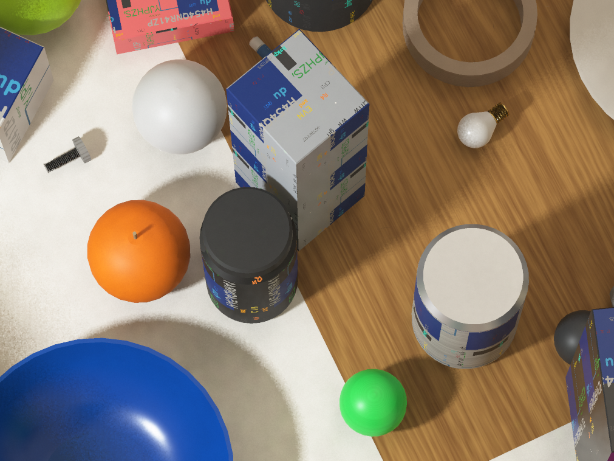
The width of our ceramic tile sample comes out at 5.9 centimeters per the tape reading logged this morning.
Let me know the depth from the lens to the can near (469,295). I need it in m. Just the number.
1.69
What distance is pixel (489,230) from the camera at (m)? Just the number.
1.7
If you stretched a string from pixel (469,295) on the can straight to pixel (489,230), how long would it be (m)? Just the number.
0.05
